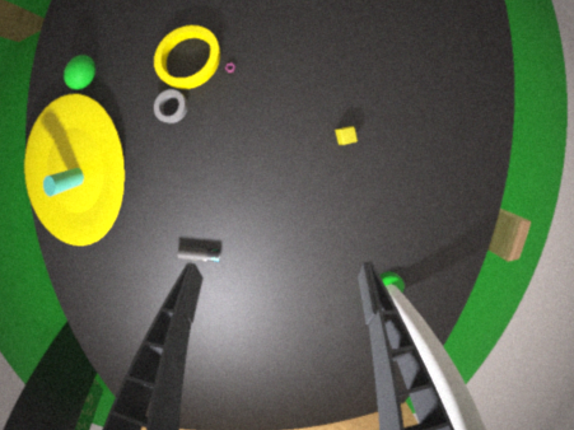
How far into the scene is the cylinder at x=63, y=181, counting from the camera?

0.251 m

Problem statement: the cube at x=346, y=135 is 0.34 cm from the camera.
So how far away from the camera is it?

That 0.34 cm doesn't fit this picture. I'd estimate 0.338 m.

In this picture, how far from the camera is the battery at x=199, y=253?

0.365 m

